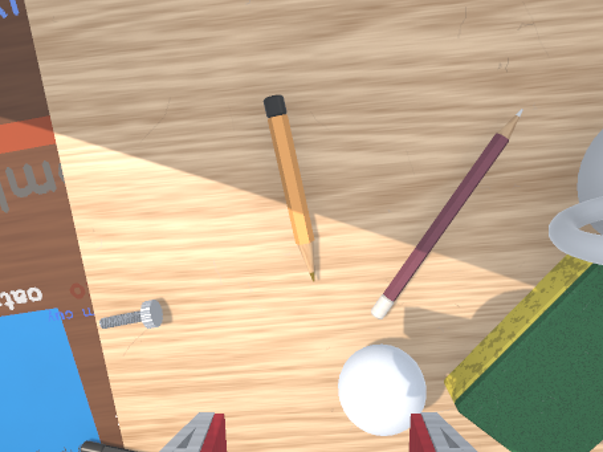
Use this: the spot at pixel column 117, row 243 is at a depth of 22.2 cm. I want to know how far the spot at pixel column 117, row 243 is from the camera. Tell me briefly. Depth: 22.2 cm.
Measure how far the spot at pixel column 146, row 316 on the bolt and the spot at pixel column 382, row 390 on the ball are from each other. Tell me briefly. It comes to 12.1 cm.
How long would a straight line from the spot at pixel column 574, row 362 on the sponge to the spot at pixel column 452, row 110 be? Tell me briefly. 13.1 cm
